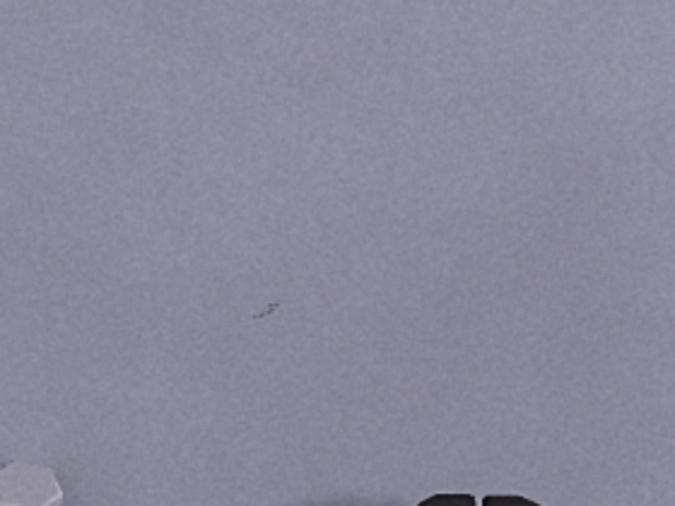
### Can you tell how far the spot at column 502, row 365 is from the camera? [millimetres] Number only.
129

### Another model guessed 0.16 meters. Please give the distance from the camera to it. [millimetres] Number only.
129

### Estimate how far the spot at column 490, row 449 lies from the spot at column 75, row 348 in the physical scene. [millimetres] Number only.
40

